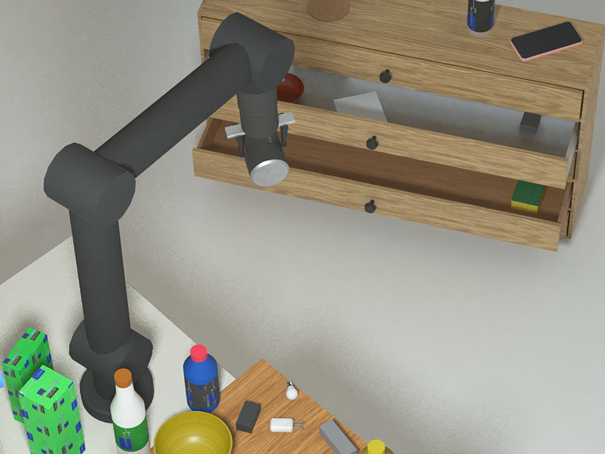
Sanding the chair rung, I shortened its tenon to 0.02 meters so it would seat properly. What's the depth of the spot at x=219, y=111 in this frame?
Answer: Around 4.86 meters.
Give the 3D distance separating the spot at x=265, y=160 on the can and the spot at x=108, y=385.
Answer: It comes to 0.5 meters.
